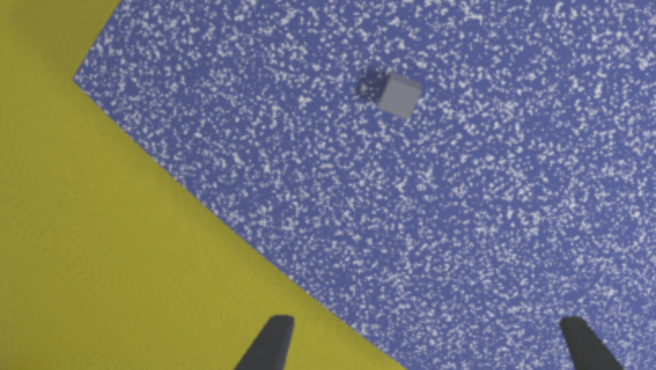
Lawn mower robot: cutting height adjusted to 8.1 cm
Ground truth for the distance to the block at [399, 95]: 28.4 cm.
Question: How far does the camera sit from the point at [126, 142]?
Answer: roughly 88.5 cm

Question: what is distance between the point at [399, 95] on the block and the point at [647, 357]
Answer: roughly 36.3 cm

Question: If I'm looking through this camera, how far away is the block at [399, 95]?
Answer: 28.4 cm

